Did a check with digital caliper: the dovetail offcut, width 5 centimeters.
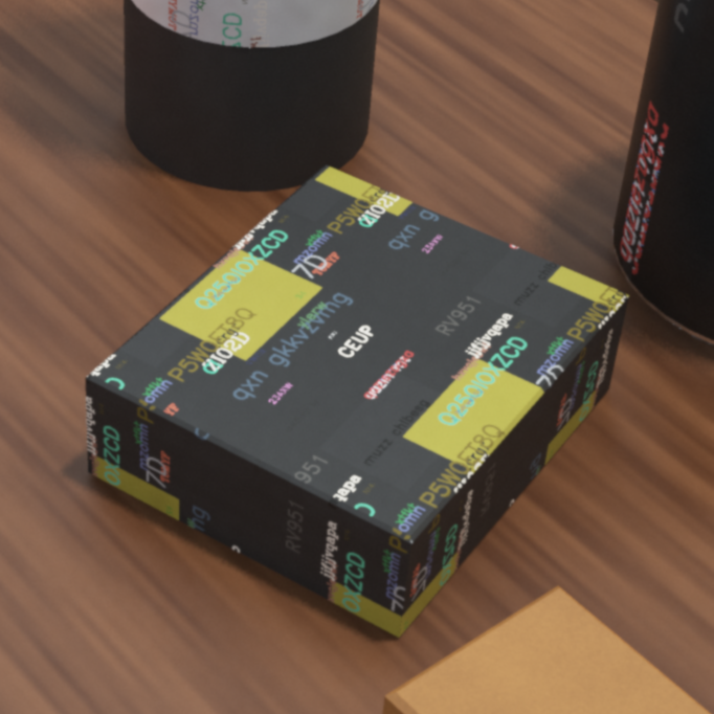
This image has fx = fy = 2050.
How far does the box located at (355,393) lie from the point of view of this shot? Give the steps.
Real span ~ 7.9 cm
Opposite edges: (183, 291), (533, 477)
Span in pixels = sqrt((533 - 183)**2 + (477 - 291)**2) = 396 px
Distance = focal length * real span / span in pixels = 2050 * 7.9 / 396 = 40.9 cm
